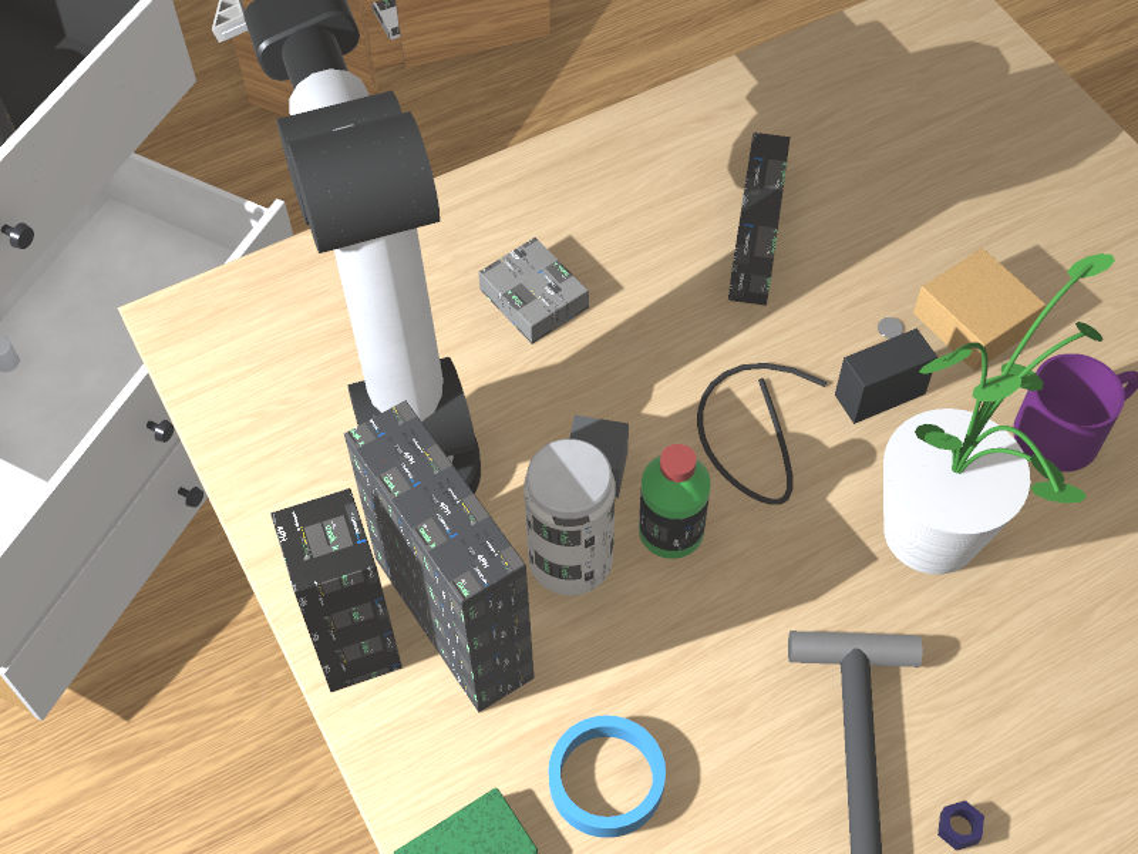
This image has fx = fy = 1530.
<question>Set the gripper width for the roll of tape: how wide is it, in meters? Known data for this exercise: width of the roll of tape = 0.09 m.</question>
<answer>0.09 m</answer>
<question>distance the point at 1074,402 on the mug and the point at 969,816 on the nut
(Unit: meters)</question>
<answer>about 0.41 m</answer>
